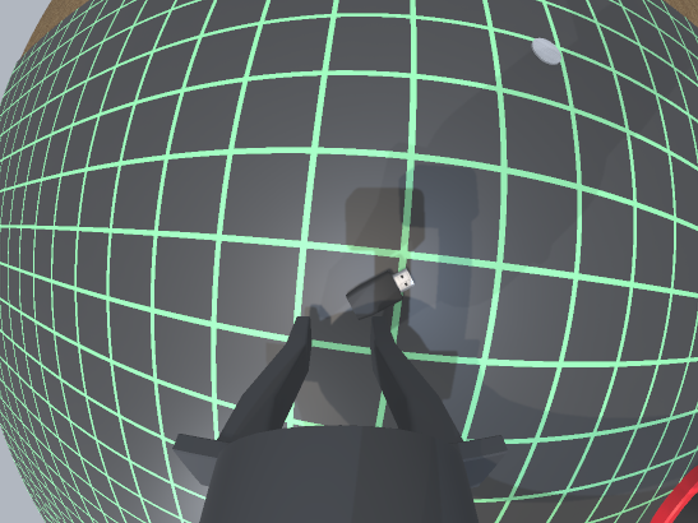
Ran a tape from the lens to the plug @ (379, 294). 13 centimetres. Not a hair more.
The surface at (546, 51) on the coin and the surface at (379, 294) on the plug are 17 centimetres apart.
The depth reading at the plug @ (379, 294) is 13 centimetres.
